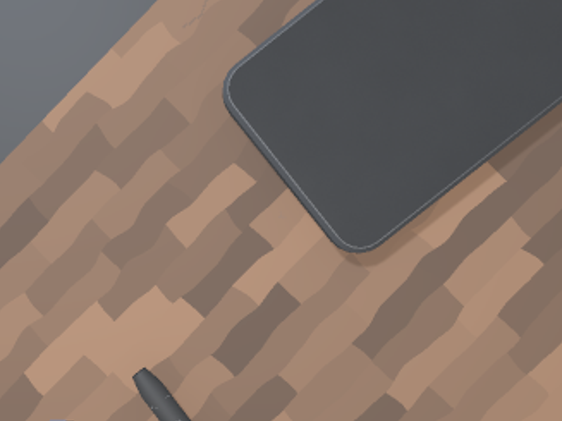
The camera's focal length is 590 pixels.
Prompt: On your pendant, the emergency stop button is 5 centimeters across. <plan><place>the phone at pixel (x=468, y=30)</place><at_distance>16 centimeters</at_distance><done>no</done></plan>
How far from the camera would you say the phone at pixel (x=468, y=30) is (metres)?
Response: 0.208 meters.

